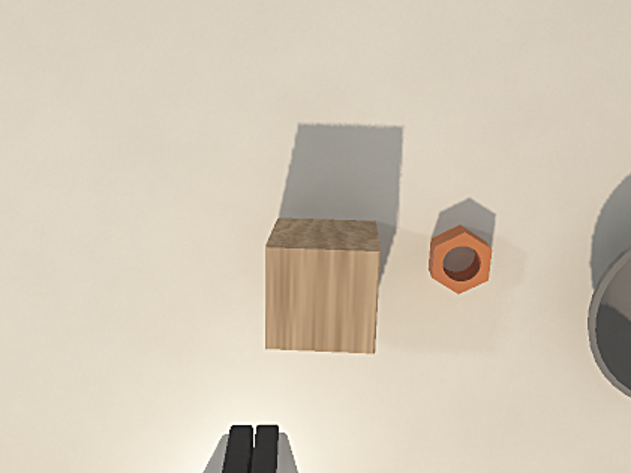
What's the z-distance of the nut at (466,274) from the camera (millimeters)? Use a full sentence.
The camera is separated from the nut at (466,274) by 286 millimetres.
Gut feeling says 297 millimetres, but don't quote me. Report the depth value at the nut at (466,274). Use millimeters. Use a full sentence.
The nut at (466,274) has a depth from the camera of 286 millimetres.
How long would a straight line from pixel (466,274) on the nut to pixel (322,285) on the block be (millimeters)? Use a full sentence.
The Euclidean distance from pixel (466,274) on the nut to pixel (322,285) on the block measures 77 millimetres.
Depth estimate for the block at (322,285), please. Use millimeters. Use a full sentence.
Relative to the camera, the block at (322,285) sits at a depth of 250 millimetres.
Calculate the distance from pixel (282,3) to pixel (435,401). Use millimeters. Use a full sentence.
The vector from pixel (282,3) to pixel (435,401) has a length of 204 millimetres.
